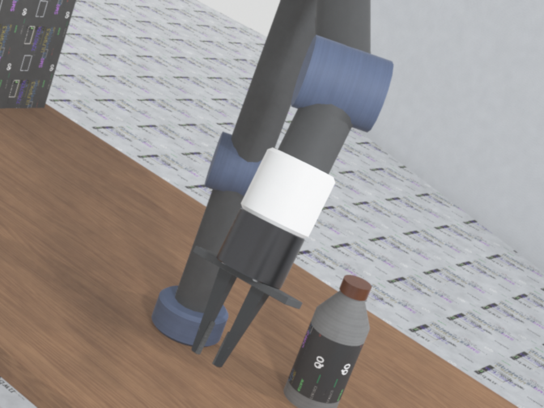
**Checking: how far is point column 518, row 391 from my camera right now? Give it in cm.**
344.6cm

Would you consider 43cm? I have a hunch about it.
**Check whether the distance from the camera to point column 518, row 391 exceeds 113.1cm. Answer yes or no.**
Yes

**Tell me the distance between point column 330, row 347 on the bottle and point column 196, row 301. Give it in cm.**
15.7cm

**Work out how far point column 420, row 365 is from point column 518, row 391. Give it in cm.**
209.4cm

